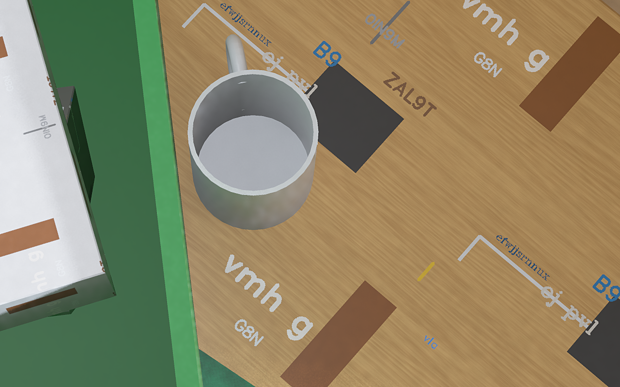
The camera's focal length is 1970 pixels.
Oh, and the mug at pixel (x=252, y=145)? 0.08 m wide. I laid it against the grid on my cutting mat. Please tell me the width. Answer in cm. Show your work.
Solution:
Physical span = 8.0 cm (as stated)
No estimate is needed, so the answer is 8.0 cm.
